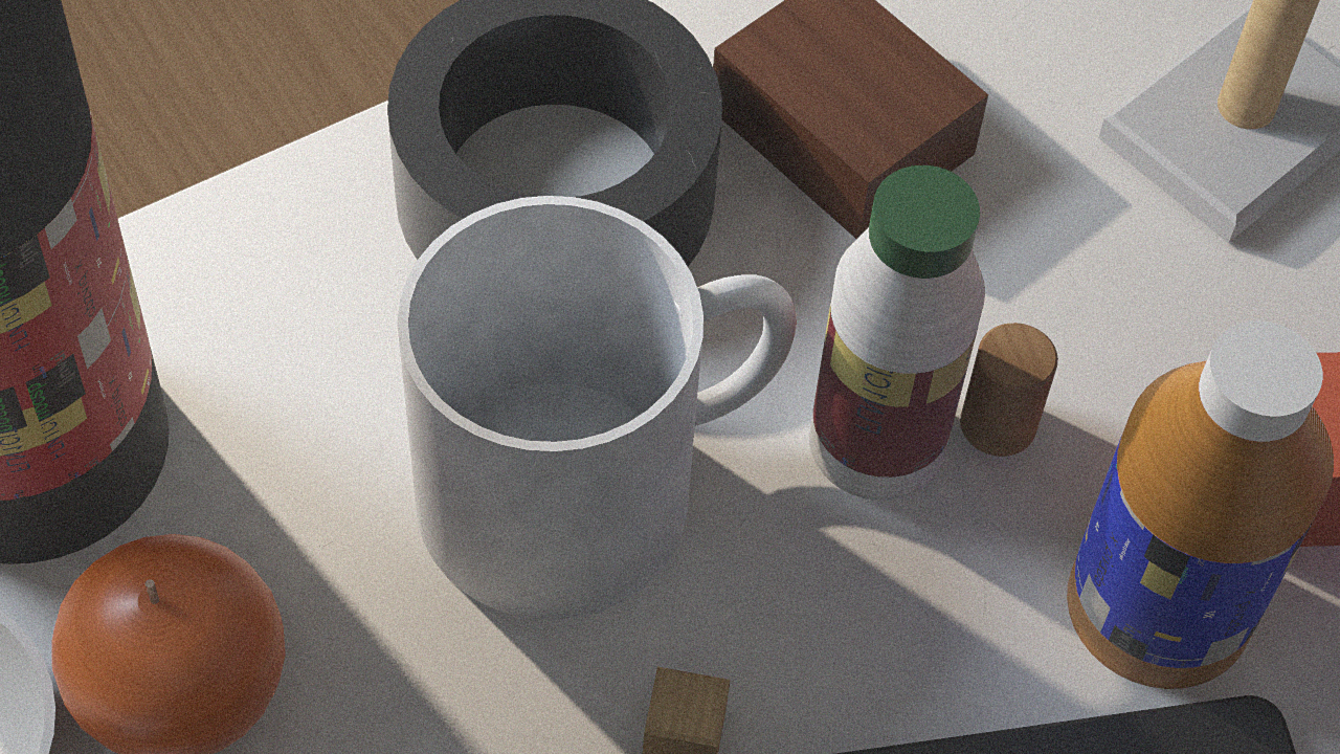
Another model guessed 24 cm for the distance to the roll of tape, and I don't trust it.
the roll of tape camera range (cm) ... 85
